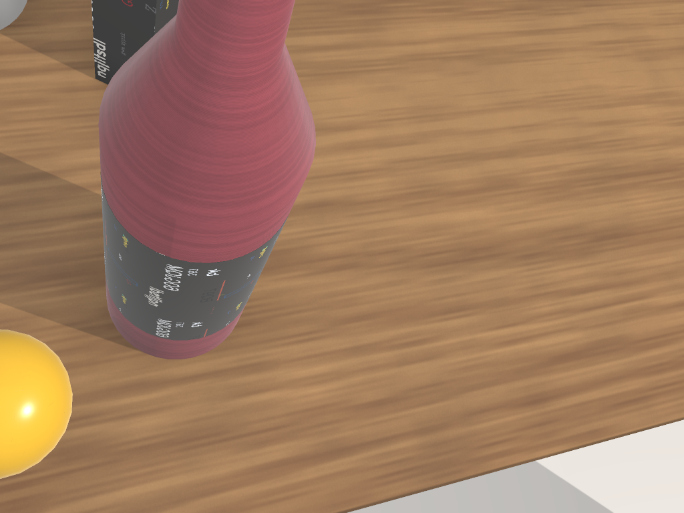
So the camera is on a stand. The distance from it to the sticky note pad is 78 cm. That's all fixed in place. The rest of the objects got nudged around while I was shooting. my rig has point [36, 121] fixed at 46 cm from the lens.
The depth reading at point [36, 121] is 46 cm.
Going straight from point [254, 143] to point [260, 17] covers 5 cm.
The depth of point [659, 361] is 51 cm.
